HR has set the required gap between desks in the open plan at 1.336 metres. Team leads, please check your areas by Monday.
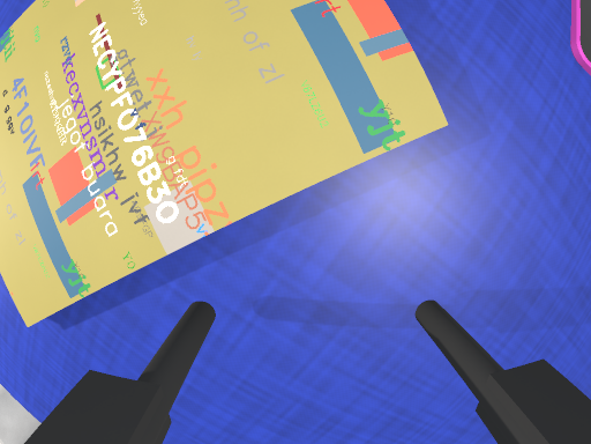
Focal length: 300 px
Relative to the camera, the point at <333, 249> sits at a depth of 0.119 metres.
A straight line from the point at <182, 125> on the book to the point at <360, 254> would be 0.084 metres long.
